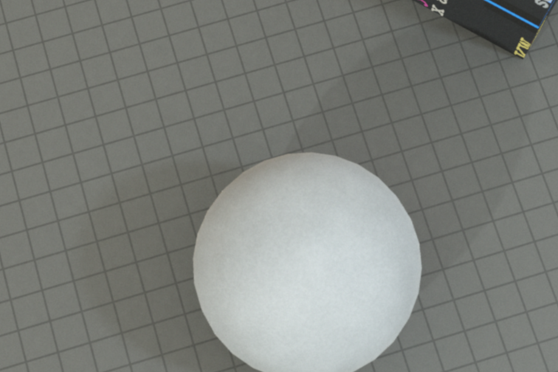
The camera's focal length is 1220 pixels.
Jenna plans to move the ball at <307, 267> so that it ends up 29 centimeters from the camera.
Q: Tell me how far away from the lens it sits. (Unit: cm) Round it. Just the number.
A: 33
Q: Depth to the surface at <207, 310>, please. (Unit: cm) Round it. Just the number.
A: 35
